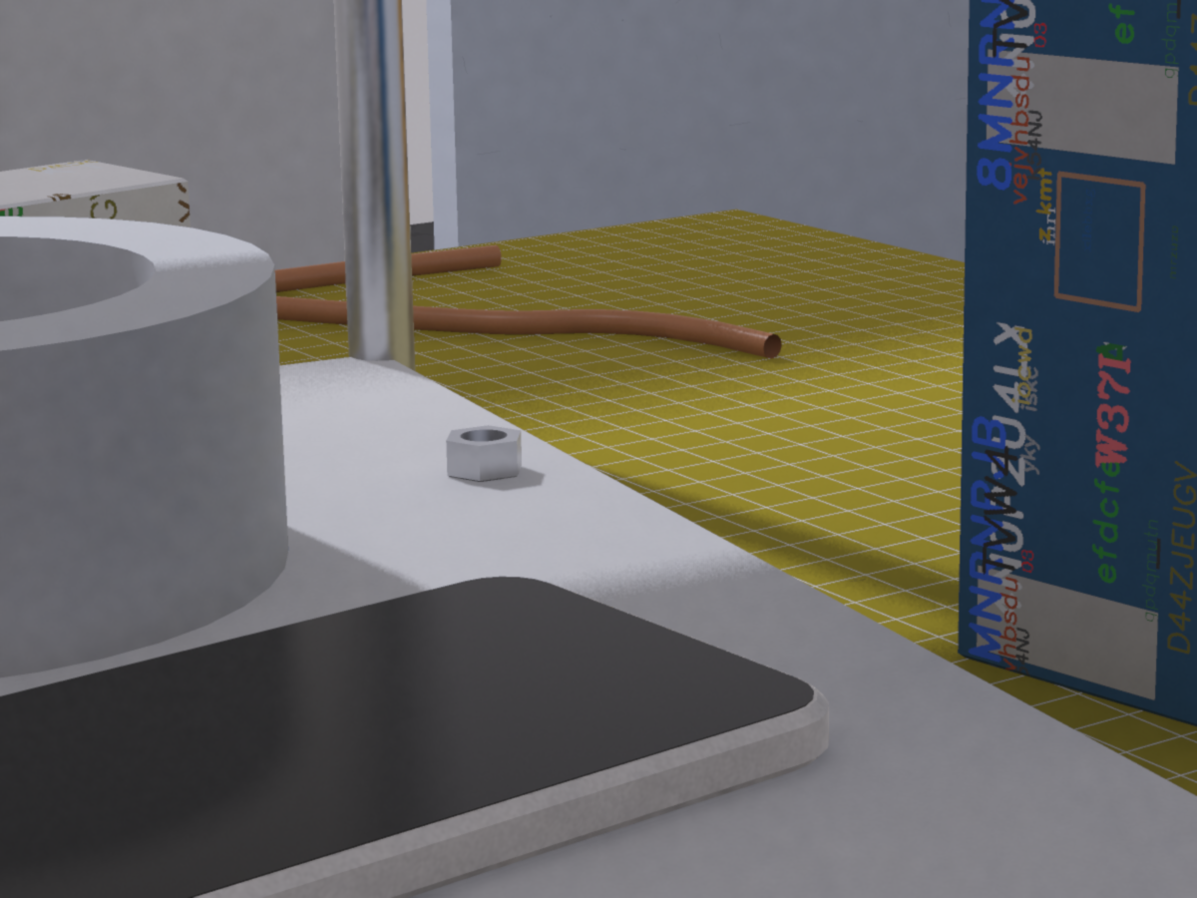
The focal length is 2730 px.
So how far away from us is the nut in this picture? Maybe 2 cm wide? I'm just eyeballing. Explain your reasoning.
True size ≈ 1.3 cm
Edges: (447, 453), (521, 453)
Apparent size = 521 - 447 = 74 px
Distance = focal length * true size / apparent size = 2730 * 1.3 / 74 = 48.0 cm
